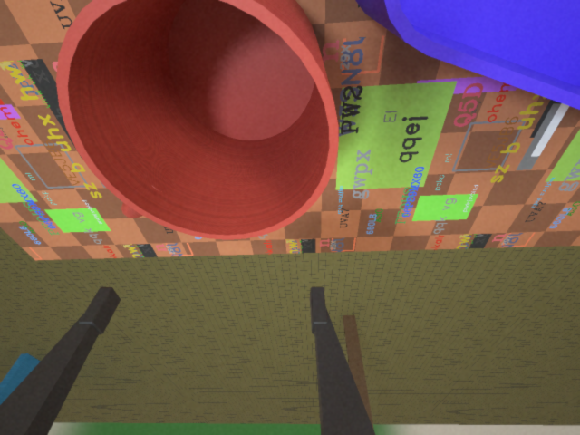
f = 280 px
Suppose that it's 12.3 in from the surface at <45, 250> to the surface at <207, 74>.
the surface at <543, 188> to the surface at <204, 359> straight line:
121.8 in
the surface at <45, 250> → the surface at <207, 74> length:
12.3 in
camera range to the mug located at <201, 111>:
8.6 in
